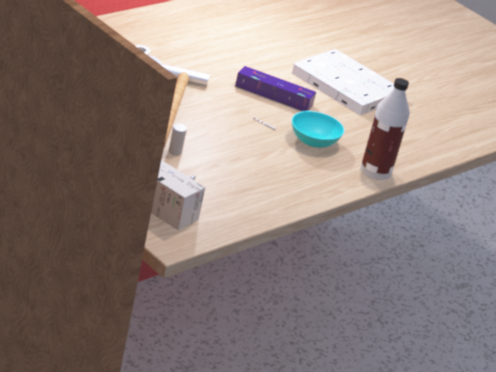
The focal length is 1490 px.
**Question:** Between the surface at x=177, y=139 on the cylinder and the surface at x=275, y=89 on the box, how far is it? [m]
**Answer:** 0.37 metres

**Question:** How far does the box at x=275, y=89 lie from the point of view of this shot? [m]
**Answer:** 3.32 metres

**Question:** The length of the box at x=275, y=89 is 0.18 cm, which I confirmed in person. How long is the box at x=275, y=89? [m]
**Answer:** I think there's been a mix-up: it looks like 0.18 metres, not 0.18 cm.

